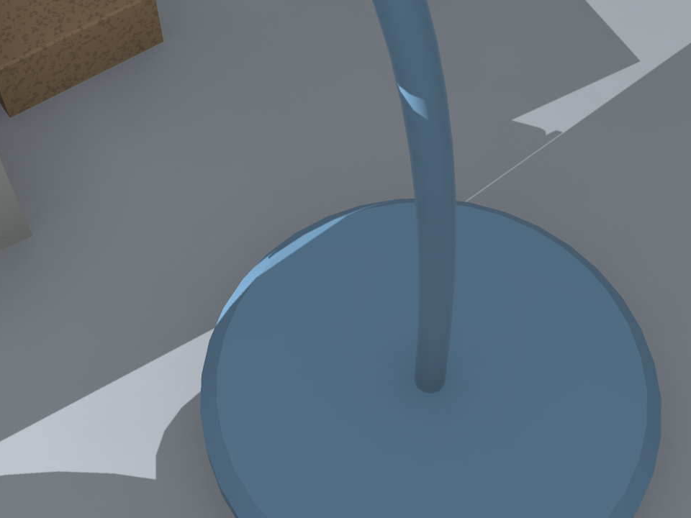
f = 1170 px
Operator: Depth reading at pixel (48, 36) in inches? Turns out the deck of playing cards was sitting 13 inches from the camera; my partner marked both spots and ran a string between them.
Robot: 15 inches
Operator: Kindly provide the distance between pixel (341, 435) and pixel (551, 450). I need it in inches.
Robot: 2 inches
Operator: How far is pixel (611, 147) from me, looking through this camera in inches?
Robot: 15 inches
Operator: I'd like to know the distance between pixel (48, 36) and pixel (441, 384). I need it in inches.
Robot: 7 inches
